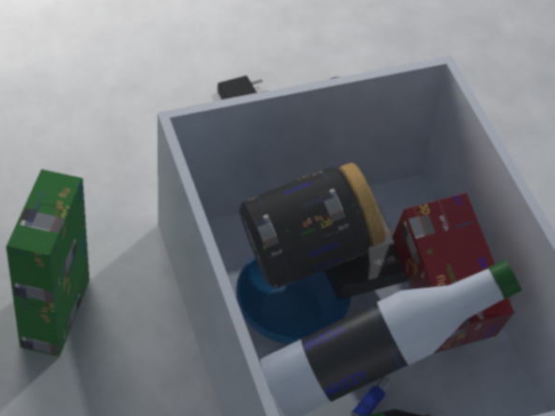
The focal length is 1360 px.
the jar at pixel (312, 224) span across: 11.9 cm
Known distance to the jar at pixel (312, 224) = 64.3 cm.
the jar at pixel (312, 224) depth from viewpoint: 64.3 cm
